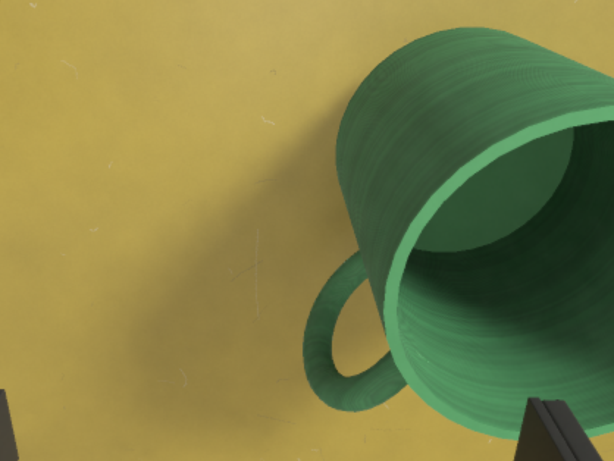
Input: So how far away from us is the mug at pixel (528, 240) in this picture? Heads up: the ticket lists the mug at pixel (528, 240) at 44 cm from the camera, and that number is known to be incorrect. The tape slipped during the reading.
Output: 23.4 cm.
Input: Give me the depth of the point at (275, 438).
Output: 29.2 cm.
